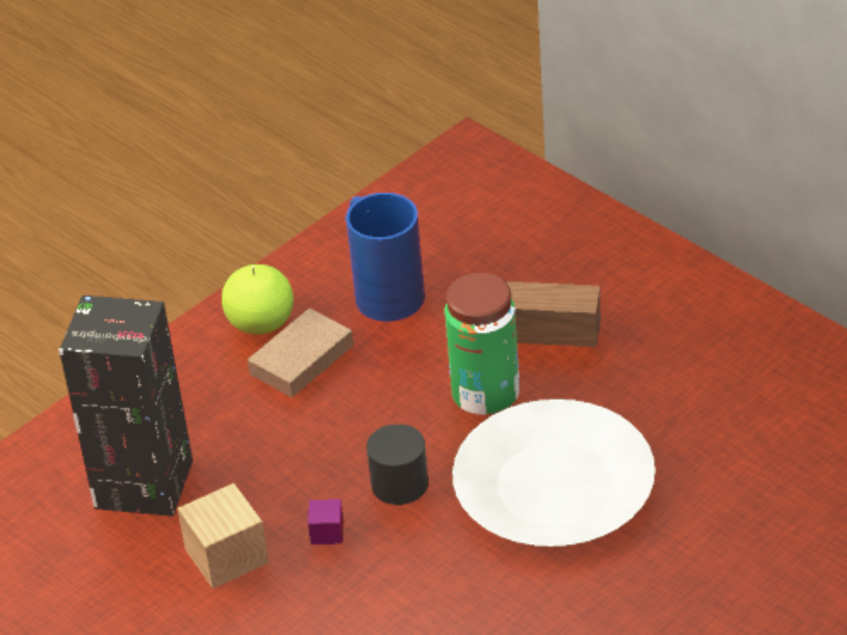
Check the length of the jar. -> Approx. 0.14 metres
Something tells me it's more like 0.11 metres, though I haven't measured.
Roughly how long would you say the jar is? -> Approx. 0.14 metres
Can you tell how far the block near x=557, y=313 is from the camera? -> Approx. 2.5 metres
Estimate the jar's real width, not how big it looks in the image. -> Approx. 0.06 metres
